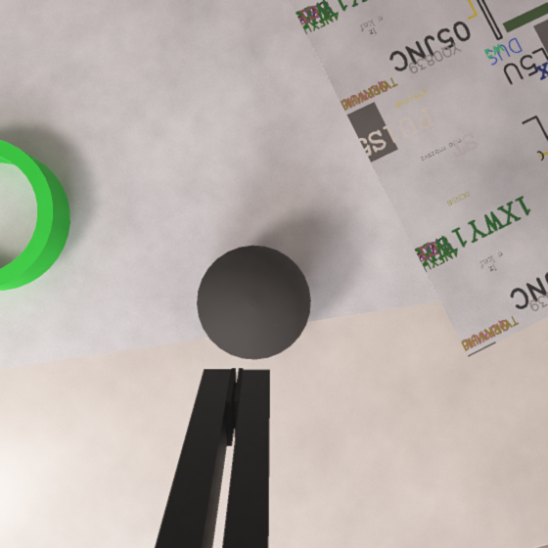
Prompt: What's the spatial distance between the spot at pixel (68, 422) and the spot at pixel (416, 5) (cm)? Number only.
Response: 36.7

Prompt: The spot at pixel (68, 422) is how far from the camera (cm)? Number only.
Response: 28.7

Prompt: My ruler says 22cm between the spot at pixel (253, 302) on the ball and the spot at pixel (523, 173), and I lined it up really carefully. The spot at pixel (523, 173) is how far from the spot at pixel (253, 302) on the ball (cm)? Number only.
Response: 22

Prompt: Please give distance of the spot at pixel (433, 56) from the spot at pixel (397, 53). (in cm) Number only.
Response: 2.5

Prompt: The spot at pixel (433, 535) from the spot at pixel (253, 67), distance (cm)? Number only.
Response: 34.7

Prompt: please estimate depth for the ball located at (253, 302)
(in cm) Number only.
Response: 23.3

